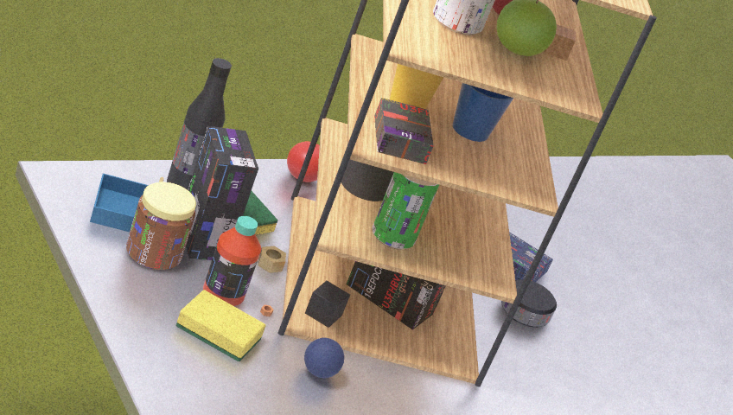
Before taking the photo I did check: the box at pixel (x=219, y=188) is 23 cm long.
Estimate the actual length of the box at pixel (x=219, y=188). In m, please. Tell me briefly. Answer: It's 0.23 m long.
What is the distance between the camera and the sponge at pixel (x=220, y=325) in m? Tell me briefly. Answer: It's 2.36 m away.
